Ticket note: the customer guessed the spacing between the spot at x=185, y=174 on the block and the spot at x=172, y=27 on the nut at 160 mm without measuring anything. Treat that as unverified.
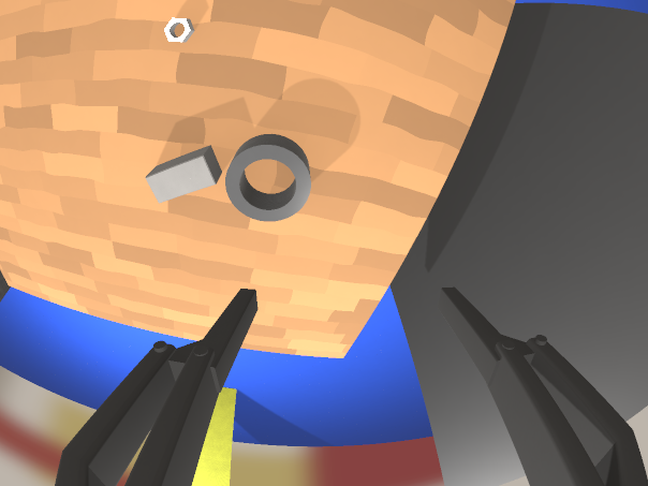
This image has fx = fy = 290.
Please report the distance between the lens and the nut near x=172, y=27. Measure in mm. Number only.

259

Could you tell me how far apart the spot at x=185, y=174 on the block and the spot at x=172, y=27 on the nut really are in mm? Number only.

202

